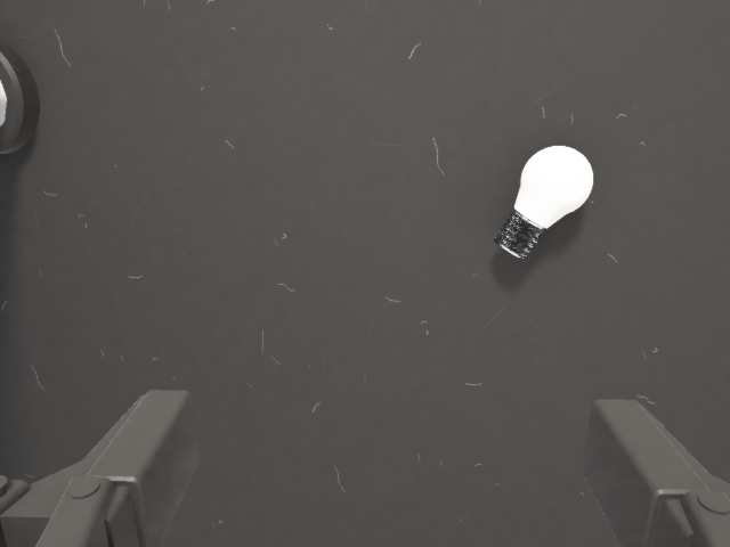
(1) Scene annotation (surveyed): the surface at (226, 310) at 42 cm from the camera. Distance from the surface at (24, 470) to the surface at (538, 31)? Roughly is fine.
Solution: I get 55 cm.
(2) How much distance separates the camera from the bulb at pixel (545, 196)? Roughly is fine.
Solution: Depth: 32 cm.
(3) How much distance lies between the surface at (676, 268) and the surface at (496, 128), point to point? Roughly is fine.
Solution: I get 15 cm.
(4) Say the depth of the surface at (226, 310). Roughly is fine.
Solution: It's 42 cm away.
